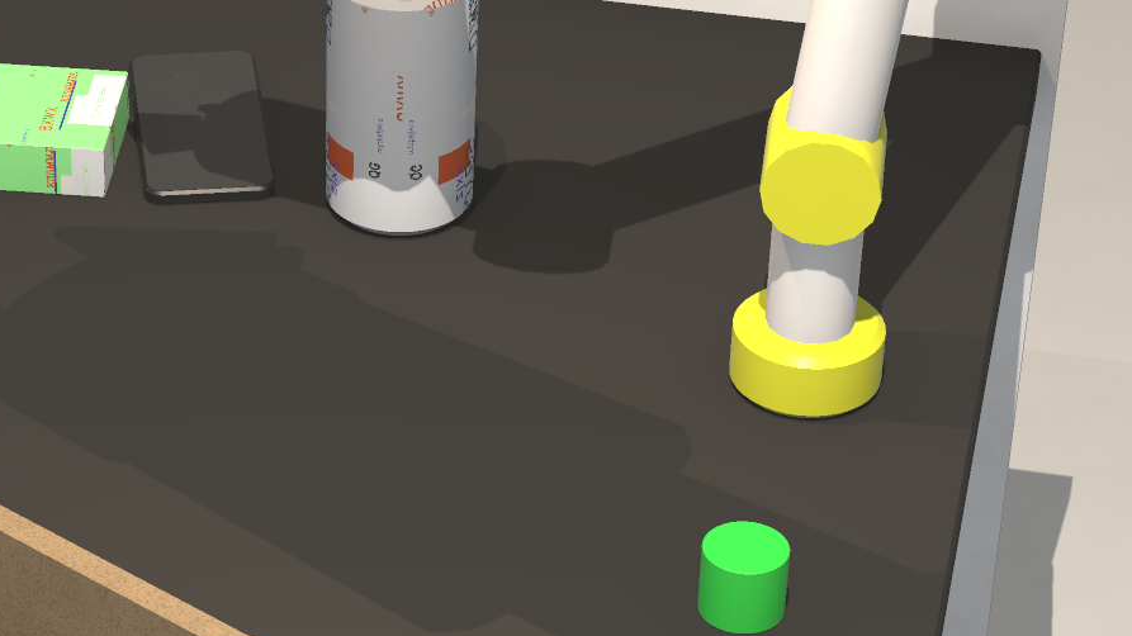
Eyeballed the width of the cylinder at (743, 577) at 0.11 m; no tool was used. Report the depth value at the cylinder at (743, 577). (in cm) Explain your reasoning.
Actual size ≈ 3.8 cm
Endpoints: (701, 574), (786, 580)
Size in pixels = √((786 − 701)² + (580 − 574)²) = 85 px
Focal length ≈ 4120 px
Distance = focal length × actual size / size in pixels = 4120 × 3.8 / 85 = 184.2 cm
